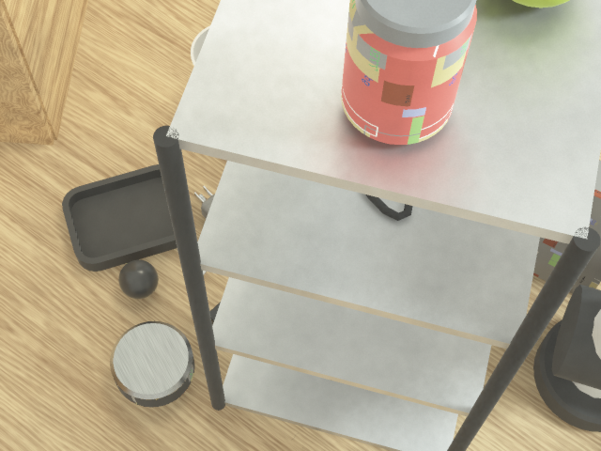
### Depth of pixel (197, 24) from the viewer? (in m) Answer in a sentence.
Its depth is about 1.237 meters.

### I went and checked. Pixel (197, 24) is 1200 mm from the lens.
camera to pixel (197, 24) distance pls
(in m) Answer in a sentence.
You said it's 1.2 meters.

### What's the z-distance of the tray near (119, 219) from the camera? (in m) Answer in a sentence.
The camera is 1.069 meters from the tray near (119, 219).

